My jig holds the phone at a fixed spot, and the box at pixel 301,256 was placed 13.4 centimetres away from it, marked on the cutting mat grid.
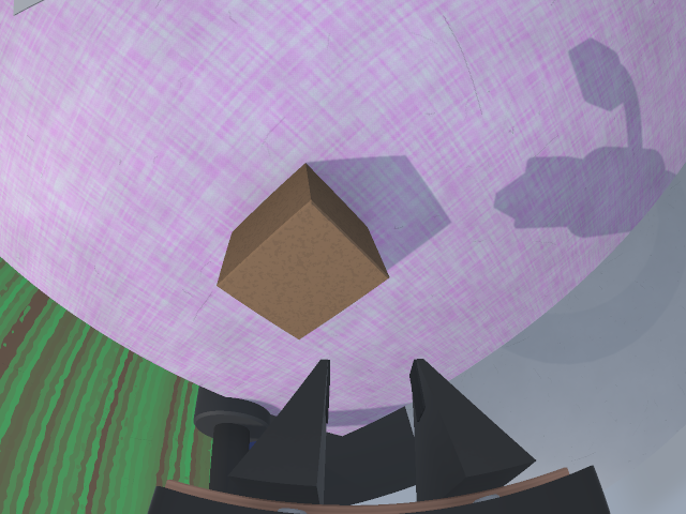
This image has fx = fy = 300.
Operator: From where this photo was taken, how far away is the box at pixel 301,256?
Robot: 13.4 centimetres
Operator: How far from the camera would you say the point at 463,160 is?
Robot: about 17.5 centimetres
